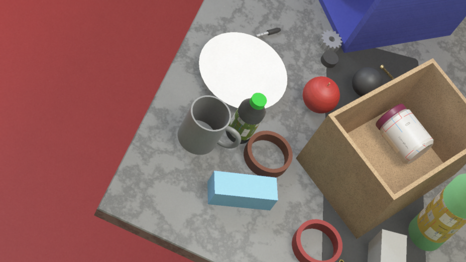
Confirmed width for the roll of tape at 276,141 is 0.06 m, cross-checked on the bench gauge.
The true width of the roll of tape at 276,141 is 0.06 m.
